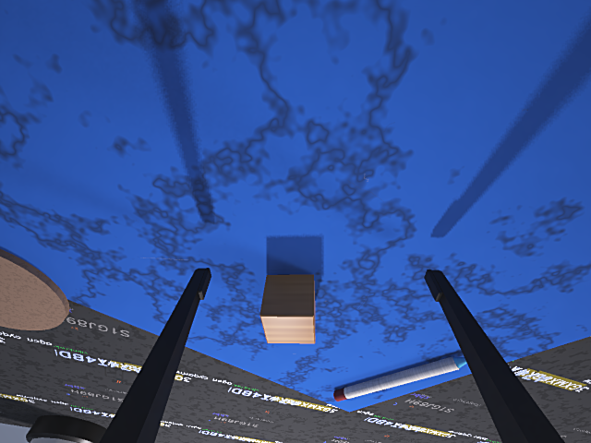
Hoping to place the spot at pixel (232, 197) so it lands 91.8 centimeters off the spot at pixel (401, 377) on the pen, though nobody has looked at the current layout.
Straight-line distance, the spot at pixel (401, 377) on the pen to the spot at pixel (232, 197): 20 centimeters.
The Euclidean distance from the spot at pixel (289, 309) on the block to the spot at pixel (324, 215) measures 5.1 centimeters.
